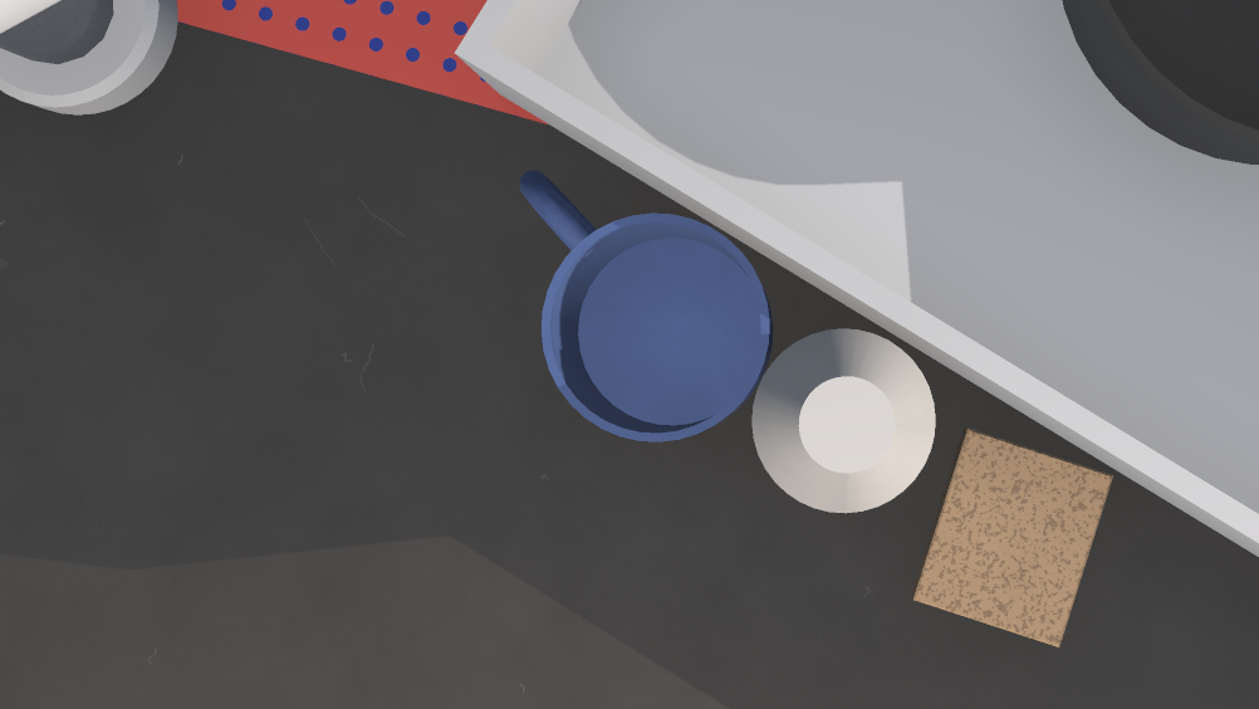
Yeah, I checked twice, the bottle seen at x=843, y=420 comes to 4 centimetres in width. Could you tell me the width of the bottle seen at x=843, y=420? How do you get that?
True size = 4.0 cm (from the question)
There's nothing to calculate: the width is 4.0 cm.
